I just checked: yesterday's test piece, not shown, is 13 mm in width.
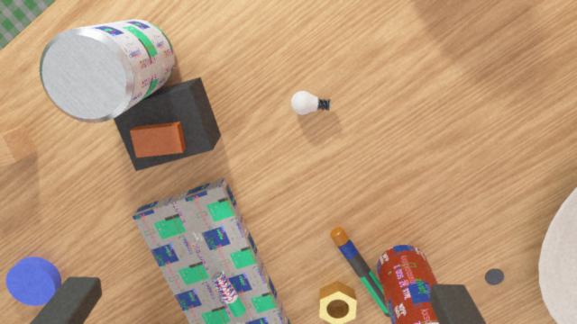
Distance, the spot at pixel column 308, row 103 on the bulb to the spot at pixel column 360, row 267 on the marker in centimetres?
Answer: 18.4cm
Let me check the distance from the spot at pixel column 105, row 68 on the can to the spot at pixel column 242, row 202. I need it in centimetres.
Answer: 21.1cm
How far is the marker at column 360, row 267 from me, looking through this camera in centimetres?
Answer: 49.4cm
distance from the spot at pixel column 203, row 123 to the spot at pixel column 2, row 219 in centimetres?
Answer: 26.4cm
